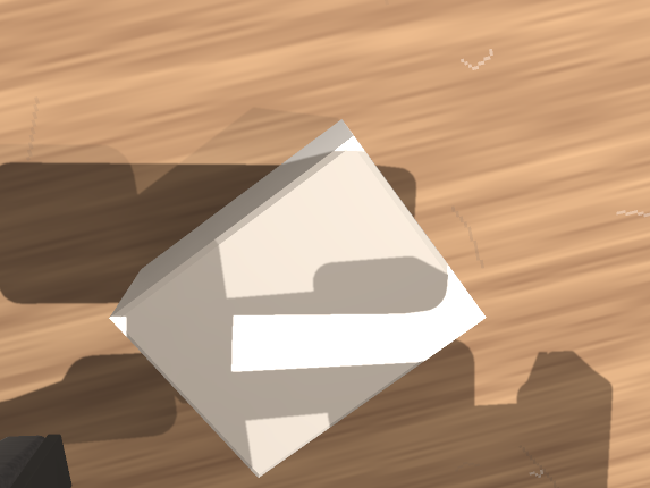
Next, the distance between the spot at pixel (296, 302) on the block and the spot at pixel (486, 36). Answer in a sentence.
The distance from the spot at pixel (296, 302) on the block to the spot at pixel (486, 36) is 0.062 m.
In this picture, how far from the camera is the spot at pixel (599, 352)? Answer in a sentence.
The distance between the lens and the spot at pixel (599, 352) is 0.149 m.
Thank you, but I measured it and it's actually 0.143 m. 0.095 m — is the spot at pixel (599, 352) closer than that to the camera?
No
